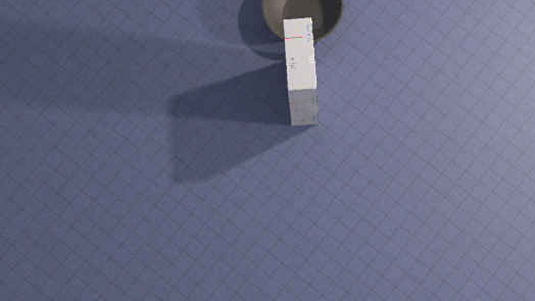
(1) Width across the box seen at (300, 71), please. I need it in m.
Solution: 0.04 metres
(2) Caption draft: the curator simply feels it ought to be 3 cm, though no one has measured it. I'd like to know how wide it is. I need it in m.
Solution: 0.04 metres
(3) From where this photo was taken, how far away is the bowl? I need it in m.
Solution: 2.35 metres
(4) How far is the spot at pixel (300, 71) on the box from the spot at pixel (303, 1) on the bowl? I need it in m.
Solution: 0.23 metres
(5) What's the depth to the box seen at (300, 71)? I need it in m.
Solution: 2.14 metres
